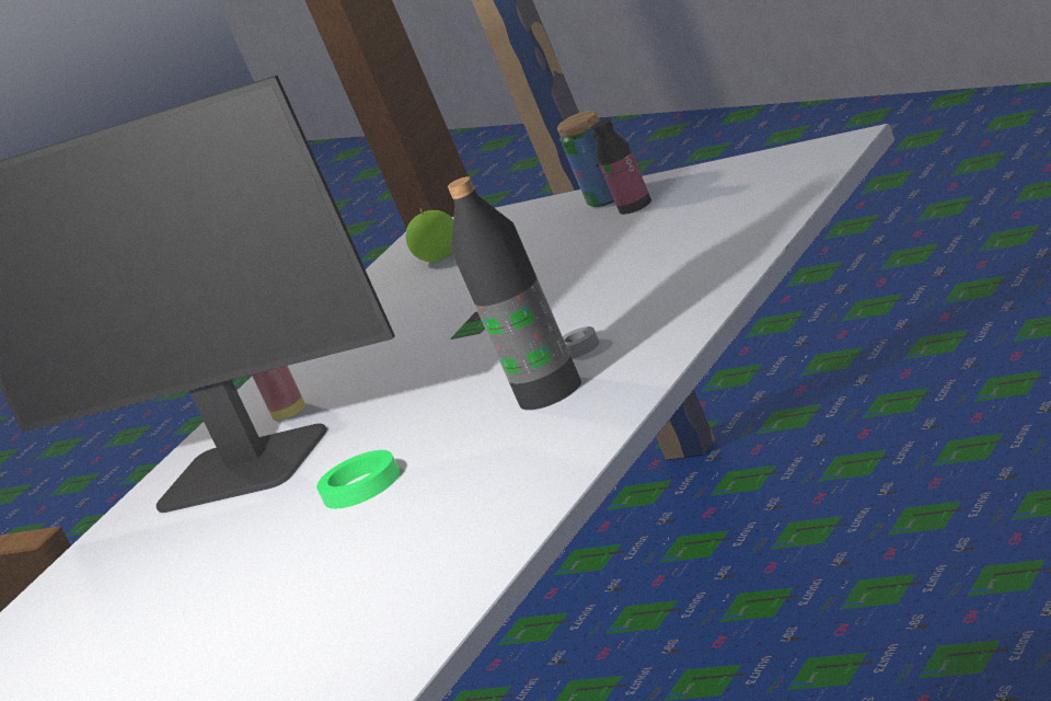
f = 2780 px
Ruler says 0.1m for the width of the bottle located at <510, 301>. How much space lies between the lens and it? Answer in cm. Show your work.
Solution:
True span ≈ 10.0 cm (given)
Edge pixels: (475, 304), (536, 278)
Span in the image = √((536 - 475)² + (304 - 278)²) = 66 px
Depth = focal length × true span / span in the image = 2780 × 10.0 / 66 = 421.2 cm
